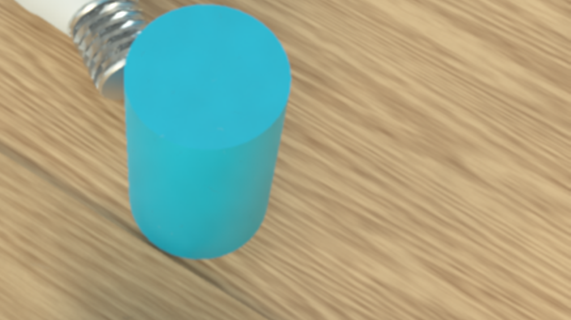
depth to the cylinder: 0.335 meters
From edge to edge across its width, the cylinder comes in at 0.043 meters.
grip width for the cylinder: 0.043 meters
